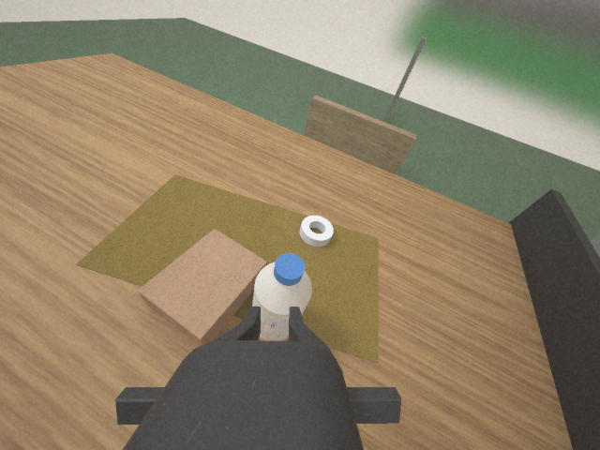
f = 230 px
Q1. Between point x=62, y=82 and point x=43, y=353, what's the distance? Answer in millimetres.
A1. 762

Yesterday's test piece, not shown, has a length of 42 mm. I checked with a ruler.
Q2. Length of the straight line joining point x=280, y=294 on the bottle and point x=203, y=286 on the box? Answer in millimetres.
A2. 120

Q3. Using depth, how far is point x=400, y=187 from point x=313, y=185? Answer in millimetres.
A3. 248

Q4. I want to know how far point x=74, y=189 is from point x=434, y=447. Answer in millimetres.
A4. 656

